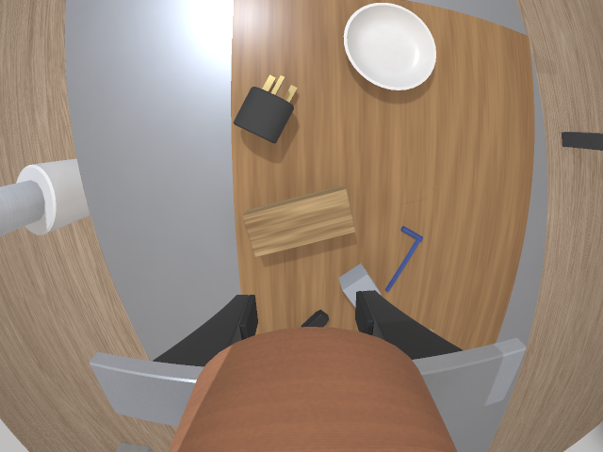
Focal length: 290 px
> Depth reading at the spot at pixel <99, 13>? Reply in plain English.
The spot at pixel <99, 13> sits 8.5 in from the camera.
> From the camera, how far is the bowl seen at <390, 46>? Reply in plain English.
The bowl seen at <390, 46> sits 9.4 in from the camera.
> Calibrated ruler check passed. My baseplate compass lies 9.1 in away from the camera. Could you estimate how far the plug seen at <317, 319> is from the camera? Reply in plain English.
The plug seen at <317, 319> is at a depth of 11.9 in.
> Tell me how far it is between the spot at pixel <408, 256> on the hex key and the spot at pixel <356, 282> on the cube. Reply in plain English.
A string stretched from the spot at pixel <408, 256> on the hex key to the spot at pixel <356, 282> on the cube would measure 2.7 in.
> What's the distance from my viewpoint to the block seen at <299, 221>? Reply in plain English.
Along the camera's viewing axis, the block seen at <299, 221> is 10.2 in out.
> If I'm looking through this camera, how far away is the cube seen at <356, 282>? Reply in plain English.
The z-distance from the camera to the cube seen at <356, 282> is 10.8 in.
